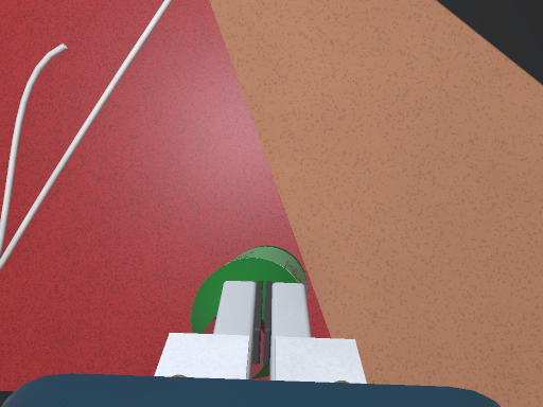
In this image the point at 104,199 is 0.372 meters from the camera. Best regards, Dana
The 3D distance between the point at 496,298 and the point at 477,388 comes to 0.073 meters.
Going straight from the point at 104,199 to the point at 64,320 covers 0.11 meters.
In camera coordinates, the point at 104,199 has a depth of 0.372 meters.
